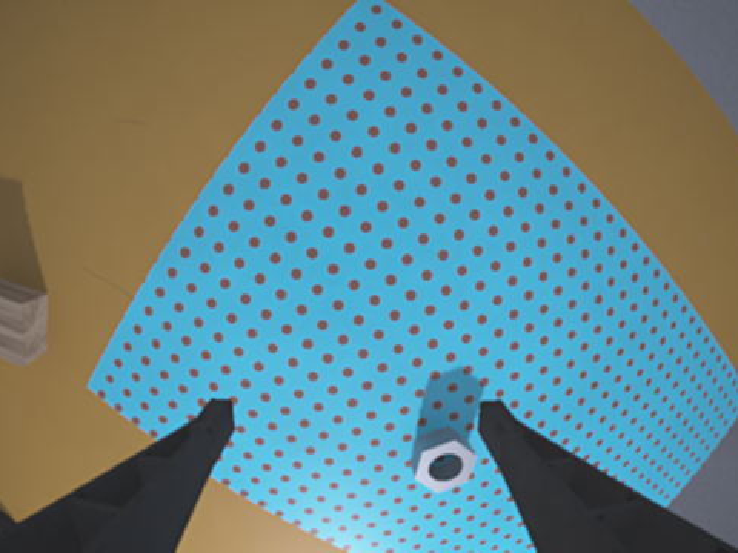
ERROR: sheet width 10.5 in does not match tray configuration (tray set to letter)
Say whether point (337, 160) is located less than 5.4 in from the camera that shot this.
no
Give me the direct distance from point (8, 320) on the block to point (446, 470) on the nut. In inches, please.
10.5 in
